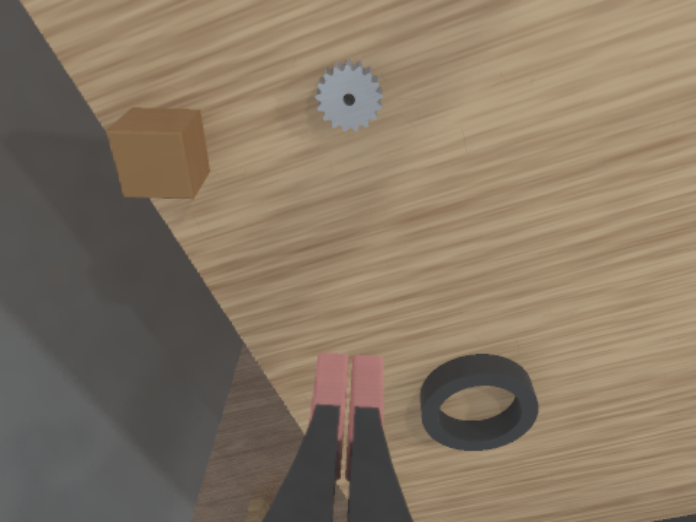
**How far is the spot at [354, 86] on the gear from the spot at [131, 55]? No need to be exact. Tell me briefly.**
I get 14 centimeters.

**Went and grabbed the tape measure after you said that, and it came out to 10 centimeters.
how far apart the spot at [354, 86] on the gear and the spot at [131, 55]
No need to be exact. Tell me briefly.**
No need to estimate: it's 10 centimeters.

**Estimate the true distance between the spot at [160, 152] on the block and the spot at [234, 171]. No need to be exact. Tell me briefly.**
It comes to 4 centimeters.

